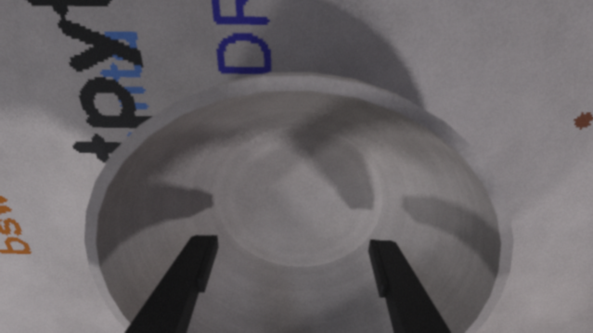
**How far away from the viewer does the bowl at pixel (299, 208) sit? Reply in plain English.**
The camera sees the bowl at pixel (299, 208) at a depth of 5.1 in.

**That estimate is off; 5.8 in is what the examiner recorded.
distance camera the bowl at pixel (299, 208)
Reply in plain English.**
Measured from the camera, the bowl at pixel (299, 208) is 5.8 in away.

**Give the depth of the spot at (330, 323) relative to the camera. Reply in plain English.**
Measured from the camera, the spot at (330, 323) is 6 in away.

